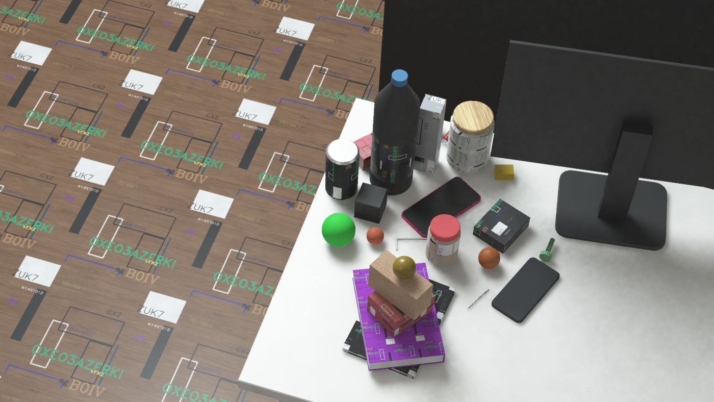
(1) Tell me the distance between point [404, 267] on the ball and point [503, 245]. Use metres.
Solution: 0.3m.
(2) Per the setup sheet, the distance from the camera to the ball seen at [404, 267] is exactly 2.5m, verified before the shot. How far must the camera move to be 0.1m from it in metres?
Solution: 2.4m.
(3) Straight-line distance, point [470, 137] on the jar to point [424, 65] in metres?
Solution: 0.5m.
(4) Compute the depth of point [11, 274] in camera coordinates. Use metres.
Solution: 3.7m.
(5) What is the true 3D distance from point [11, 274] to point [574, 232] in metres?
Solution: 1.7m.
